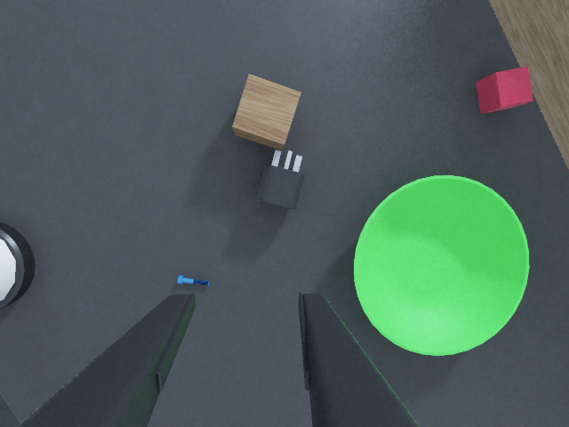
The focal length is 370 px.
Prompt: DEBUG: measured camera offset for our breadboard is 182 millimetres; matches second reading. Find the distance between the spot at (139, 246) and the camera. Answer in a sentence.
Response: The depth of the spot at (139, 246) is 380 millimetres.

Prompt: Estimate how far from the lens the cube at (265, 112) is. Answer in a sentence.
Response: The cube at (265, 112) has a depth from the camera of 331 millimetres.

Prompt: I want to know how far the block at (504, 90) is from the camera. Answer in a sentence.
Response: The distance between the lens and the block at (504, 90) is 360 millimetres.

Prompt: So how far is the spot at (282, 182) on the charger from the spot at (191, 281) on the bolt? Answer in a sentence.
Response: The spot at (282, 182) on the charger and the spot at (191, 281) on the bolt are 140 millimetres apart.

